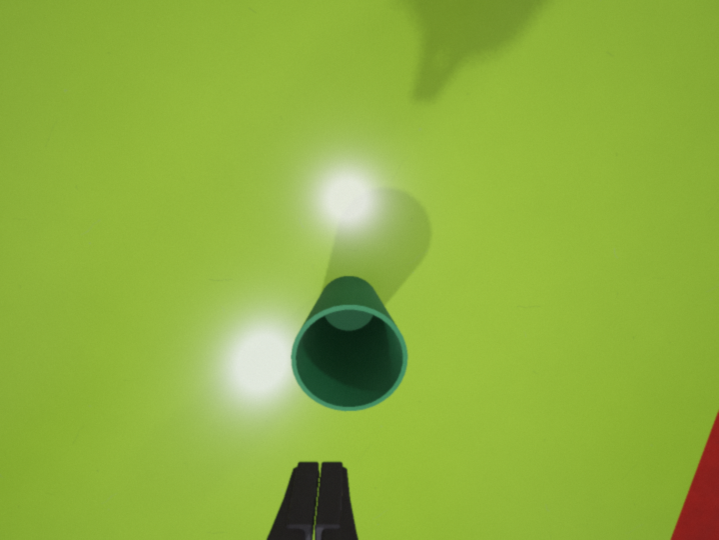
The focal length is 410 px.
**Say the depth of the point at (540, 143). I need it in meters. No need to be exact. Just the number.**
0.32

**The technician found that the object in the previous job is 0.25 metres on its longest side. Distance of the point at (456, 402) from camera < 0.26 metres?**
No.

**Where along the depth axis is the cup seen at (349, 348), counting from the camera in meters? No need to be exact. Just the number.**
0.32

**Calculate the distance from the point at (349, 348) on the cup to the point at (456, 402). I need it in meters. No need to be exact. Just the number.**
0.12

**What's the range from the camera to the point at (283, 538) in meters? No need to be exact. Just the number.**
0.11

